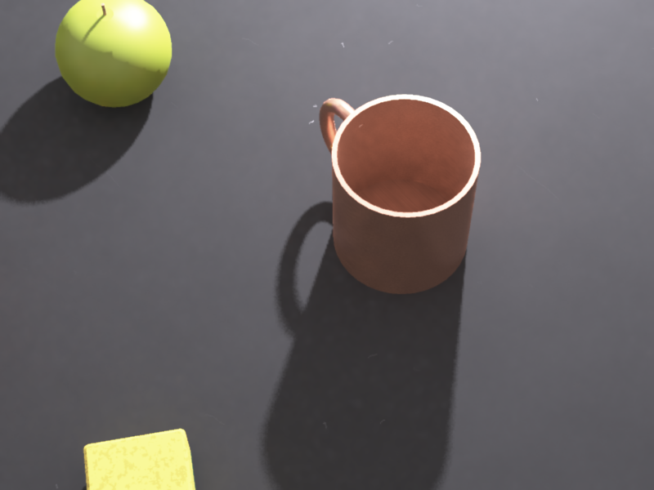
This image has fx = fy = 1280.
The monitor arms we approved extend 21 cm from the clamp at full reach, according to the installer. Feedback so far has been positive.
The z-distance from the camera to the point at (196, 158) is 89.7 cm.
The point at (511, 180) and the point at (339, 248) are 13.6 cm apart.
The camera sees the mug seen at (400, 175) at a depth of 87.7 cm.
